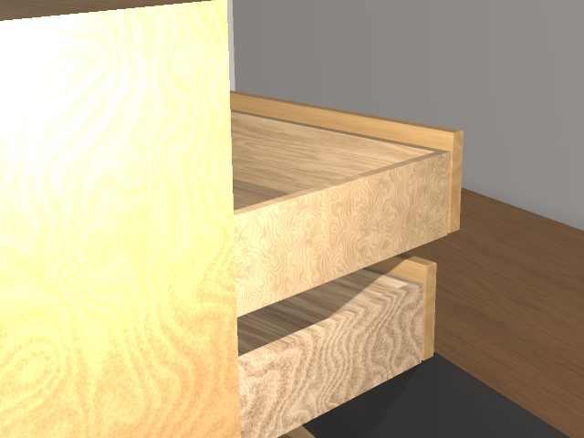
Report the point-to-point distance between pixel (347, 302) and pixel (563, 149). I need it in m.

3.06 meters

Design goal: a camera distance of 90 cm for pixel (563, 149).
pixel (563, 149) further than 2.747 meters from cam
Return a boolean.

True

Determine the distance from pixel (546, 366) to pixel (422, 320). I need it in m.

1.953 meters

